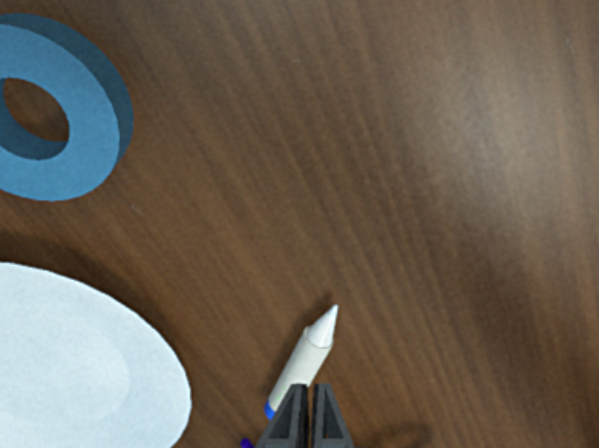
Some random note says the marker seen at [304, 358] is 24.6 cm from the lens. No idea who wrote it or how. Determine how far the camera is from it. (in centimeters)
27.9
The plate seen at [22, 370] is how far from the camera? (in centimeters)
30.7
